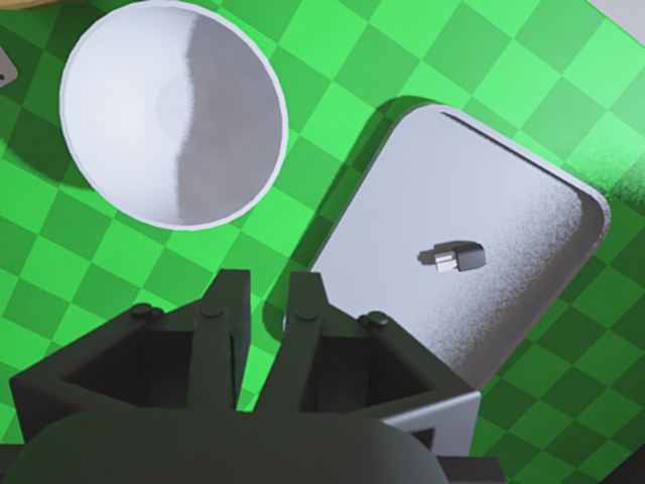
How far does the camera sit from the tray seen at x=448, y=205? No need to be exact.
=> 37 cm
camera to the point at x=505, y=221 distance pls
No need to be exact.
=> 38 cm
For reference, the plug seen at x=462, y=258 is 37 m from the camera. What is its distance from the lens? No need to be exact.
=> 37 m can't be right. It looks like about 37 cm.
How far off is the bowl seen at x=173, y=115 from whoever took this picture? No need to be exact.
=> 34 cm
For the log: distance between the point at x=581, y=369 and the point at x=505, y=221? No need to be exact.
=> 16 cm
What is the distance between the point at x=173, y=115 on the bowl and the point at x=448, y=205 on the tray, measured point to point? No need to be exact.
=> 21 cm
